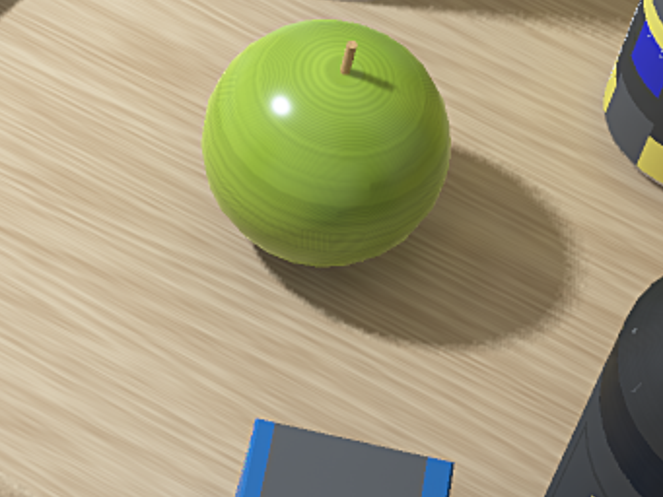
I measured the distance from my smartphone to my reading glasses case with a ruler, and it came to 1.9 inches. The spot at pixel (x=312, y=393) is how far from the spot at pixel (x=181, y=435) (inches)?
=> It comes to 1.4 inches.
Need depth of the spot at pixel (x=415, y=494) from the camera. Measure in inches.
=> It's 22.8 inches away.
